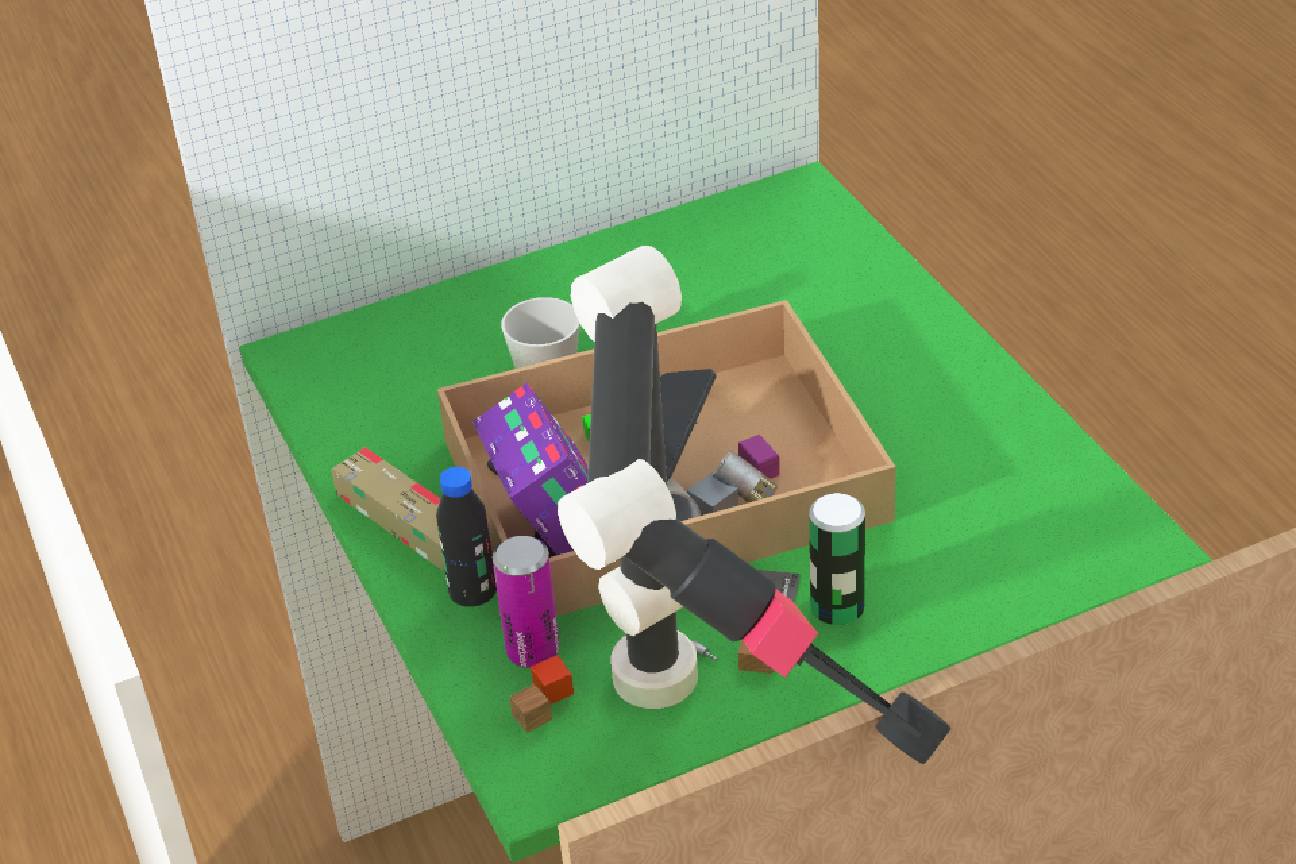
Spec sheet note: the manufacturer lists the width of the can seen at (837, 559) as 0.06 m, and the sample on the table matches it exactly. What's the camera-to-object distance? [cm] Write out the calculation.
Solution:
Actual span = 6.0 cm (as stated)
Edges: (810, 559), (864, 559)
Apparent span = 864 − 810 = 54 px
Focal length ≈ 2200 px
Distance = focal length × actual span ÷ apparent span = 2200 × 6.0 ÷ 54 = 244.4 cm
